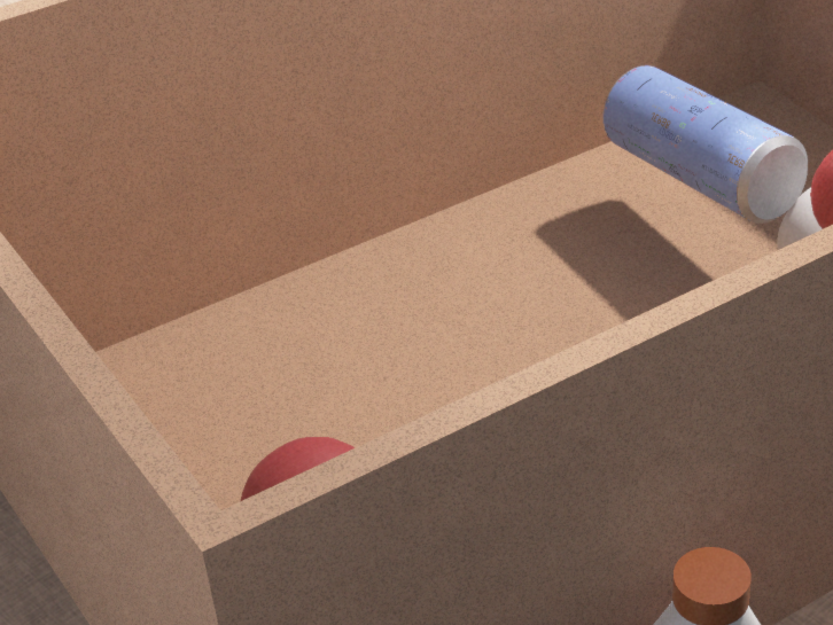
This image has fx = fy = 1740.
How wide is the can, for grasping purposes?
roughly 0.052 m
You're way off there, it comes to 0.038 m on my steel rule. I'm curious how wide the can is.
0.038 m
